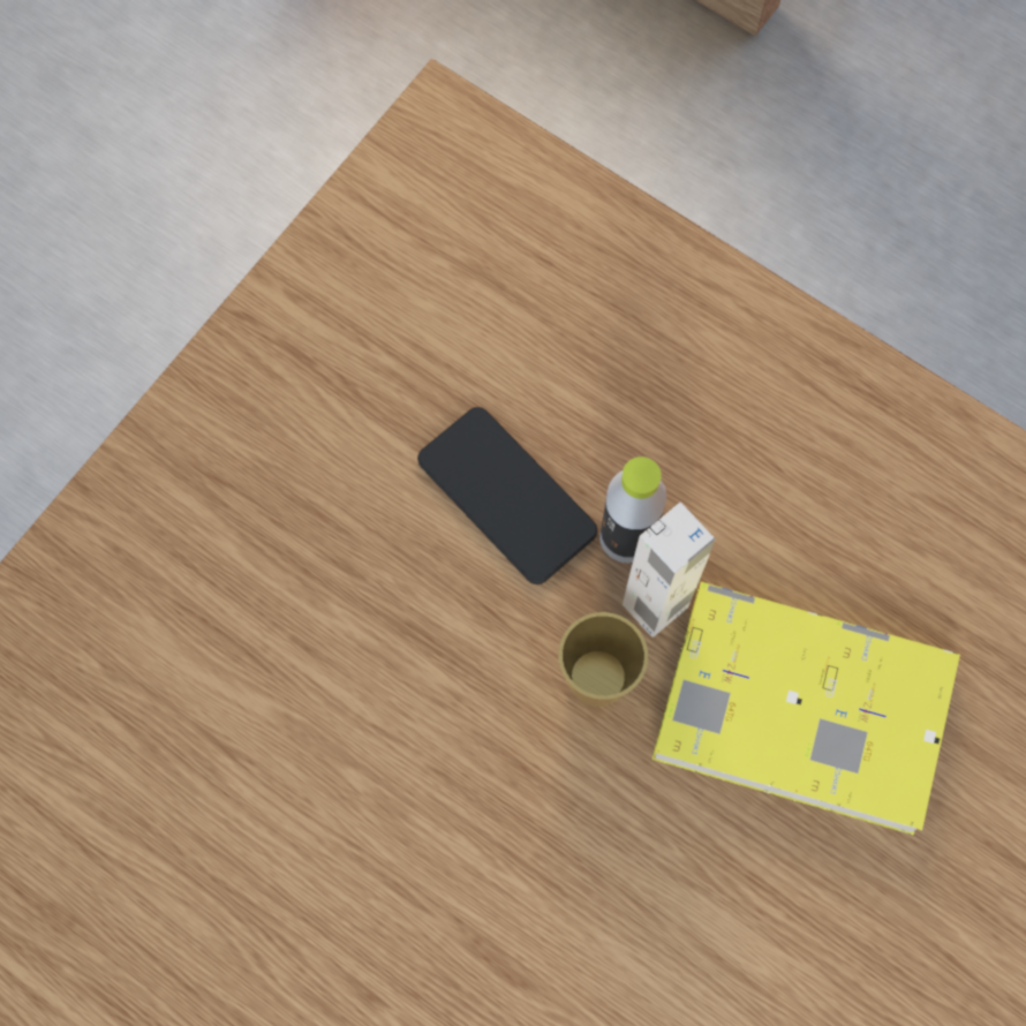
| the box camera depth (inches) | 46 |
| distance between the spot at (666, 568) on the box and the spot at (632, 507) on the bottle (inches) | 3.5 |
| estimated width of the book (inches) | 6.1 |
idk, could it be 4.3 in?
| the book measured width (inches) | 6.1 |
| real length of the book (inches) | 8.7 |
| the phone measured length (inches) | 6.3 |
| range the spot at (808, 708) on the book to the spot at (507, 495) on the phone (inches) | 12.3 |
